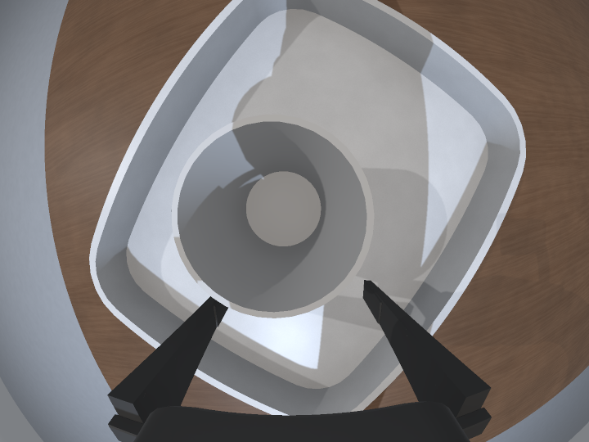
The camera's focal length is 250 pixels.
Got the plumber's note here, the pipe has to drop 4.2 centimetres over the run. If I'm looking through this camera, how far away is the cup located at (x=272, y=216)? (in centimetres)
17.6
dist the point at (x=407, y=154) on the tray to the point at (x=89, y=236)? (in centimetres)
29.2
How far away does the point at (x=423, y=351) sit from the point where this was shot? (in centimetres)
7.9
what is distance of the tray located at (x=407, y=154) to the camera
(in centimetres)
17.2
